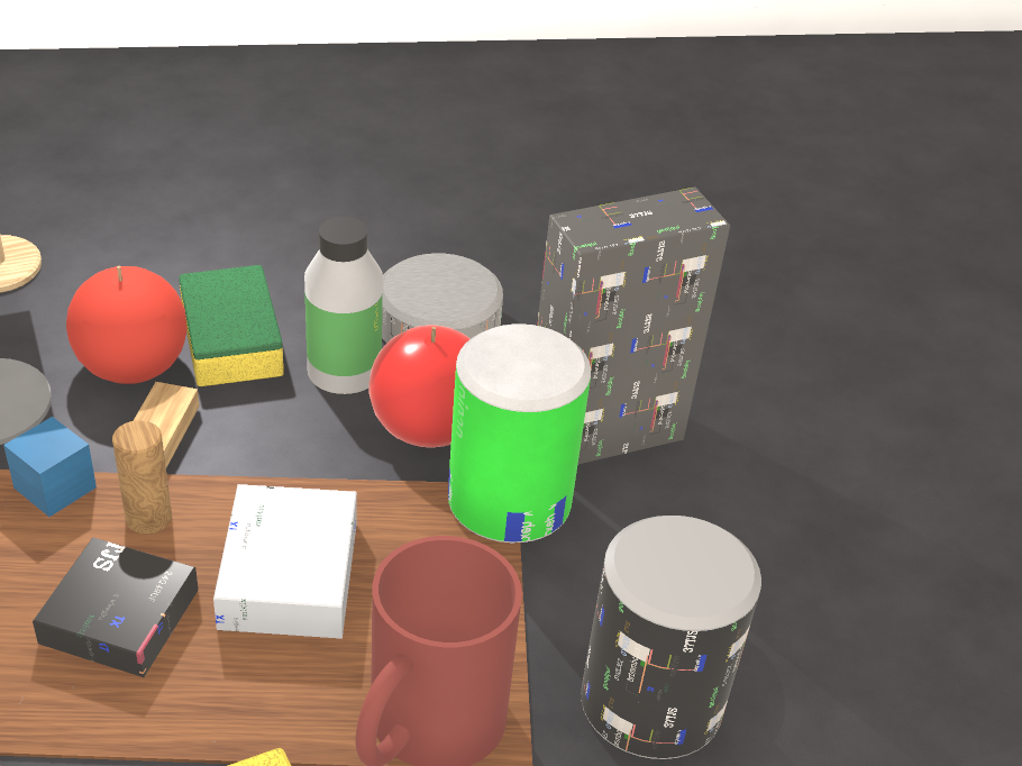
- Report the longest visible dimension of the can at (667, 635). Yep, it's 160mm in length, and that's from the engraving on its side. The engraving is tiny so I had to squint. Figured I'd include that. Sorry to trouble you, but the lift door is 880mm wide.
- 160mm
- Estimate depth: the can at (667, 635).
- 848mm
